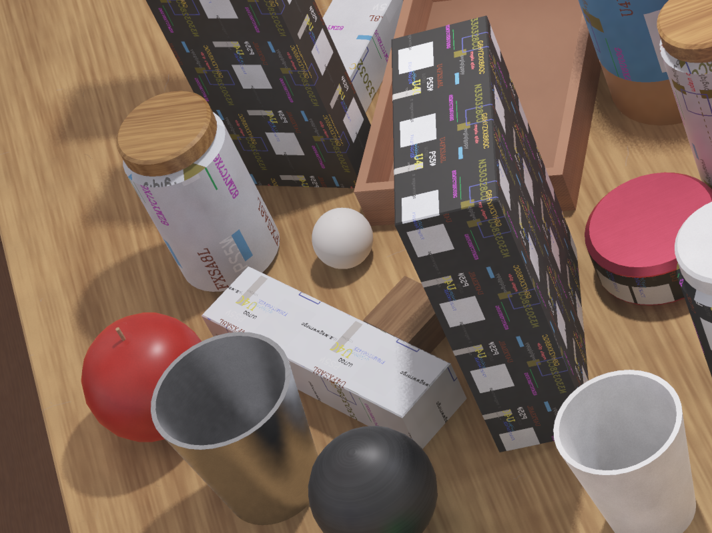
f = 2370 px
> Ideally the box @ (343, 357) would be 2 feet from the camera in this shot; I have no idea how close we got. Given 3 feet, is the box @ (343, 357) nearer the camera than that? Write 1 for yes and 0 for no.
0
